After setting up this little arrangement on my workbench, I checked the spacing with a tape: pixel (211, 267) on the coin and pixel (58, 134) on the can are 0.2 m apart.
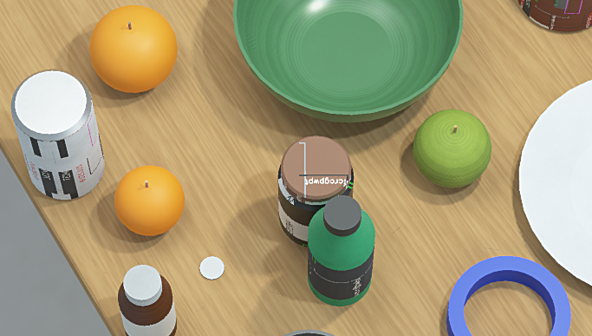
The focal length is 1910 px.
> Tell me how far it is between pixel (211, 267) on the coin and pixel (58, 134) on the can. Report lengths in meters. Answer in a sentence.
I get 0.2 m.
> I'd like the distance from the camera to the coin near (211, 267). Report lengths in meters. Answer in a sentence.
The camera is 1.78 m from the coin near (211, 267).
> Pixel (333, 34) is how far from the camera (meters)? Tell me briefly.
1.89 m.
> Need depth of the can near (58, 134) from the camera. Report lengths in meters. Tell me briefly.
Depth: 1.7 m.
